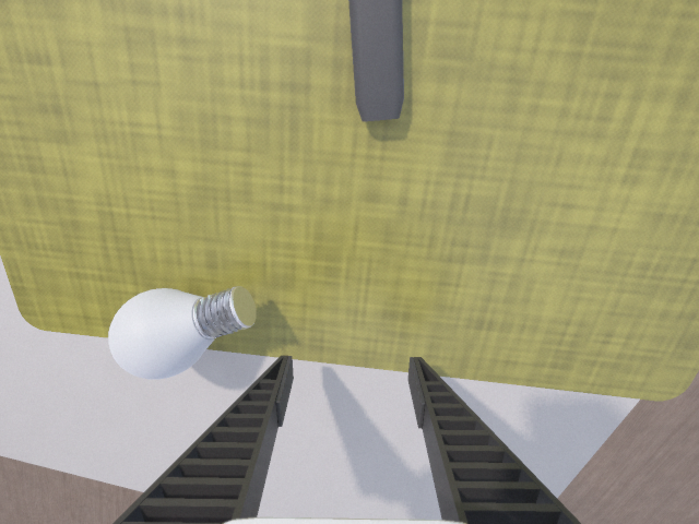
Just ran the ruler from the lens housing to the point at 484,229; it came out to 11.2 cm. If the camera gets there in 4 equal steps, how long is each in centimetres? 2.8 centimeters.
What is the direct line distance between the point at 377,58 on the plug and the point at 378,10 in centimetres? About 1 centimeter.
